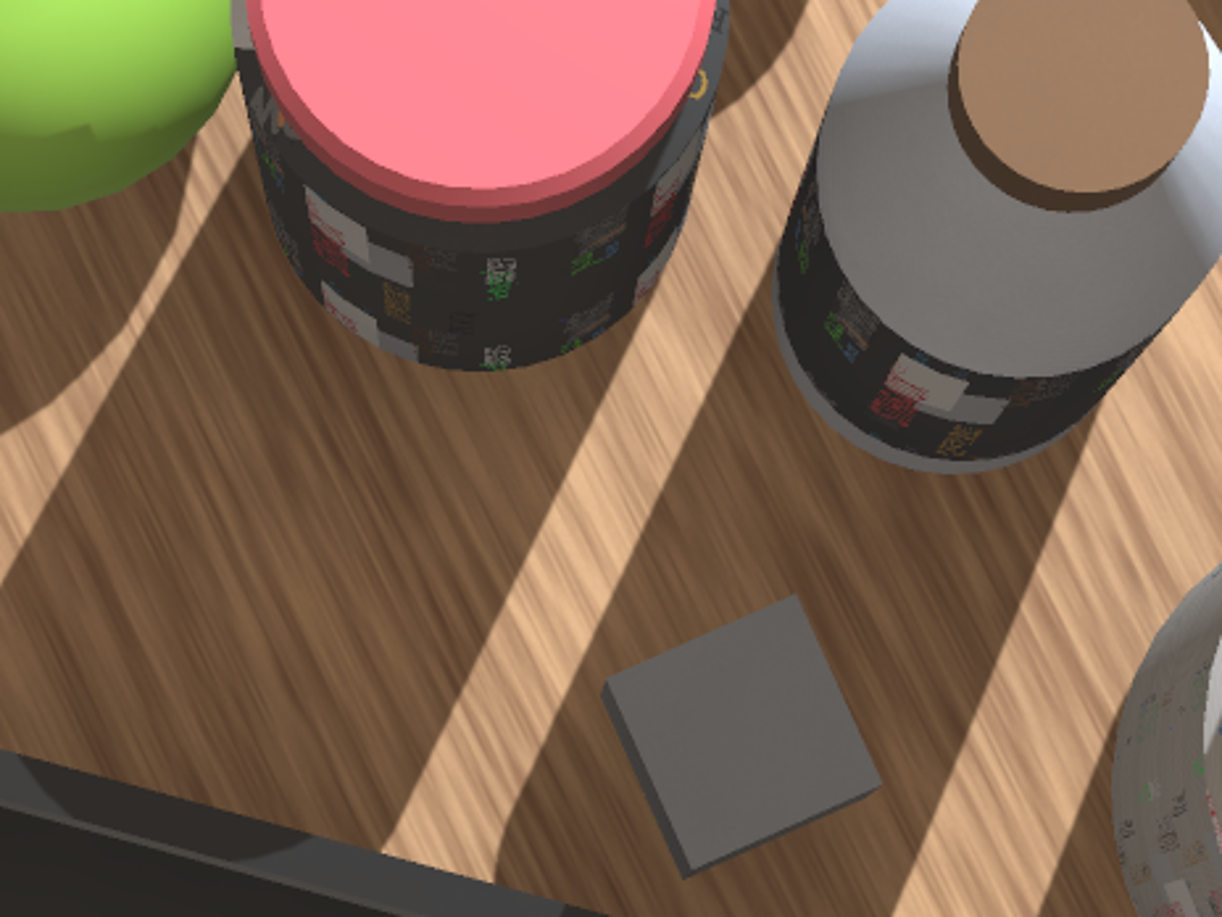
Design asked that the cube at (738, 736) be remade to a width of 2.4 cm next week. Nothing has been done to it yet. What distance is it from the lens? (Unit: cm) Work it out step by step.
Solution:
Real size ≈ 3.1 cm
Edges: (638, 781), (838, 692)
Size in pixels = √((838 − 638)² + (781 − 692)²) = 219 px
Focal length ≈ 4850 px
Depth = focal length × real size / size in pixels = 4850 × 3.1 / 219 = 68.7 cm
